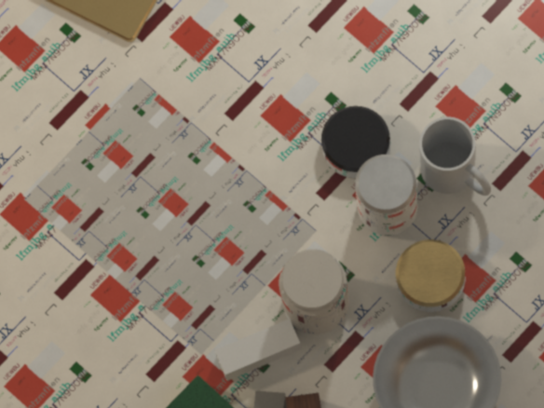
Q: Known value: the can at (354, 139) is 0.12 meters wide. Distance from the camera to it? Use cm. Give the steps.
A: True size: about 12.0 cm (given)
Edges: (325, 158), (382, 119)
Size in pixels = sqrt((382 - 325)^2 + (158 - 119)^2) = 69 px
Focal length: about 3410 px
Distance = focal length * true size / size in pixels = 3410 * 12.0 / 69 = 593.0 cm
